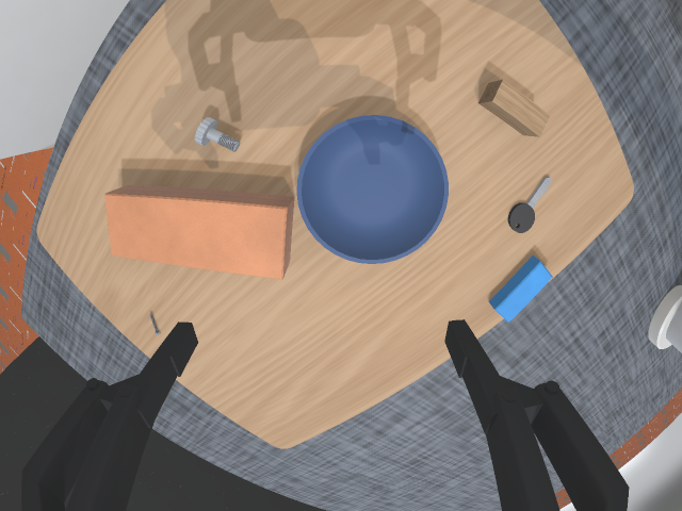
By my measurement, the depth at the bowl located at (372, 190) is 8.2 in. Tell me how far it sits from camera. Depth: 8.2 in.
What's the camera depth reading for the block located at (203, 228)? 7.5 in.
